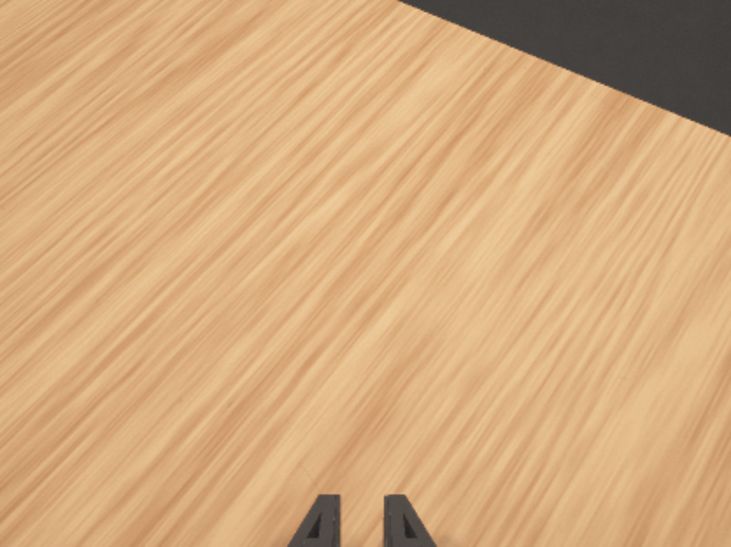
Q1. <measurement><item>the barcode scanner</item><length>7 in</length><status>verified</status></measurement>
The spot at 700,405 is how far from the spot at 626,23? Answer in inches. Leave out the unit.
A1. 63

